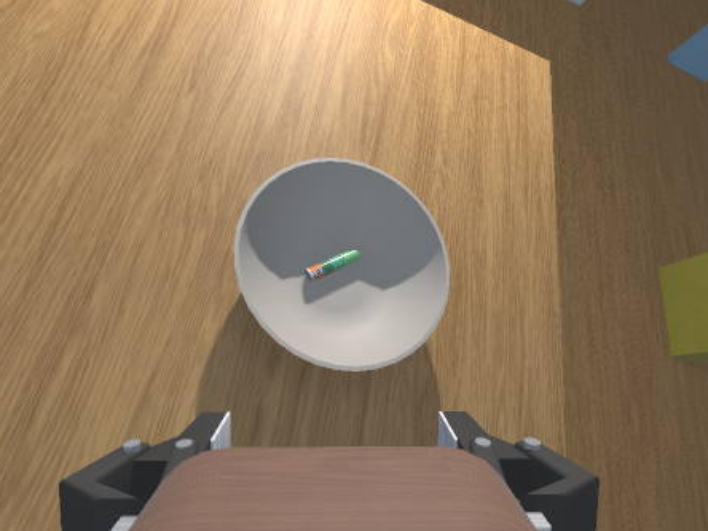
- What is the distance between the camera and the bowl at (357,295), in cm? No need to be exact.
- The bowl at (357,295) sits about 31 centimeters away.
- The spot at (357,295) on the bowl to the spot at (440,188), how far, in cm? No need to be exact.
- 14 centimeters or so.
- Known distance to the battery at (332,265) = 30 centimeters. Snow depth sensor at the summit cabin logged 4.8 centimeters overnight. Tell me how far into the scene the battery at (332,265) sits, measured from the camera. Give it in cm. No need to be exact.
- That's 30 centimeters.
